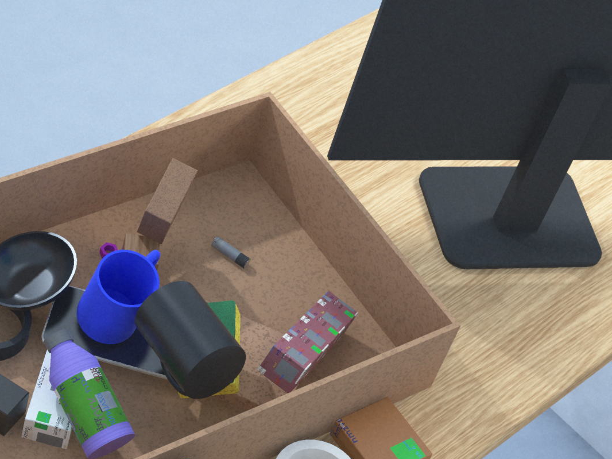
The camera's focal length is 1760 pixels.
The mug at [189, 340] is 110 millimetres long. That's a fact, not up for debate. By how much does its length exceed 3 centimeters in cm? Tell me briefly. It works out to 8 centimeters.
